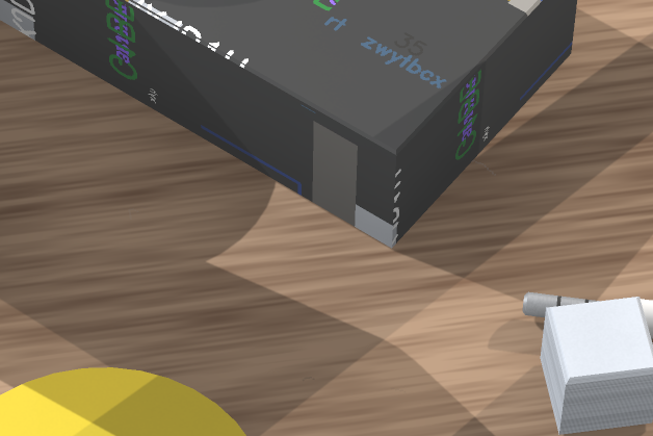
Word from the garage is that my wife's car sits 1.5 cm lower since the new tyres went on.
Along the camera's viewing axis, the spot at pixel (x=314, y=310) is 84 cm out.
